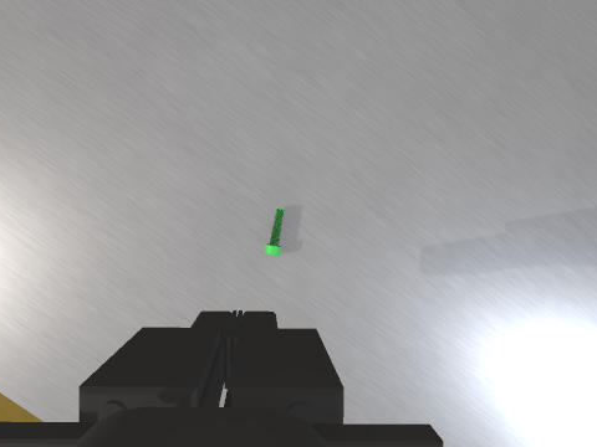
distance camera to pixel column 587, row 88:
0.225 metres
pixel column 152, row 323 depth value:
0.195 metres
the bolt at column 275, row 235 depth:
0.196 metres
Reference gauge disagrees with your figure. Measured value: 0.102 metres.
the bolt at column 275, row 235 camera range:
0.102 metres
